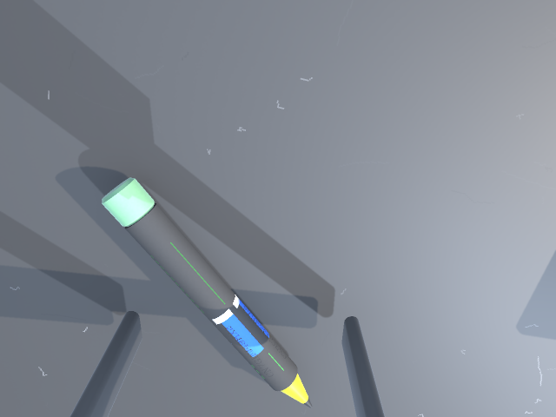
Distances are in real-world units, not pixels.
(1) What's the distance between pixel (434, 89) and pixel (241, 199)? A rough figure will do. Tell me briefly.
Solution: Roughly 7 centimeters.
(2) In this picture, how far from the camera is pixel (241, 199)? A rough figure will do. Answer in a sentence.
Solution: Pixel (241, 199) sits about 13 centimeters away.
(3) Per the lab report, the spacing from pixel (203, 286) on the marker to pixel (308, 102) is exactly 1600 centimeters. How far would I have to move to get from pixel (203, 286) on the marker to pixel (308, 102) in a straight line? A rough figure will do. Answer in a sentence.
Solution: About 7 centimeters, going by the photo. Is 1600 centimeters a typo?
